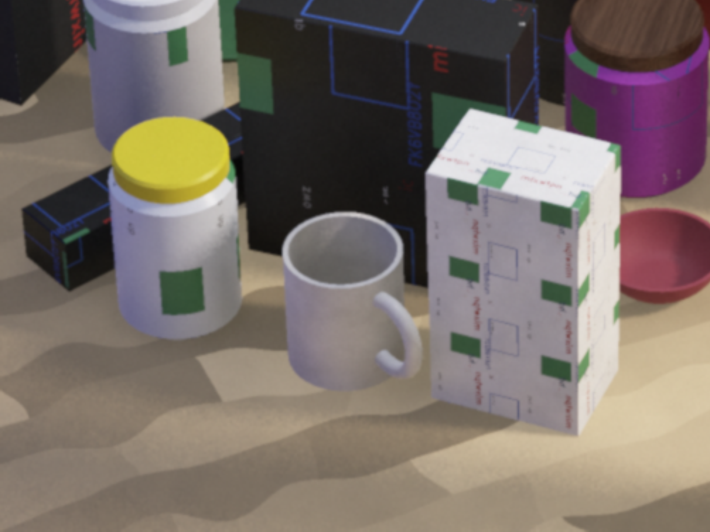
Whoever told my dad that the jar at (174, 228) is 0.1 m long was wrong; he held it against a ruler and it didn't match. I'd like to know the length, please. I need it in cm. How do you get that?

Depth: about 257.3 cm
Endpoints: (168, 117), (181, 339)
Size in the image = sqrt((181 - 168)^2 + (339 - 117)^2) = 222 px
Focal length: about 4320 px
Actual size = depth * size in the image / focal length = 257.3 * 222 / 4320 = 13.2 cm
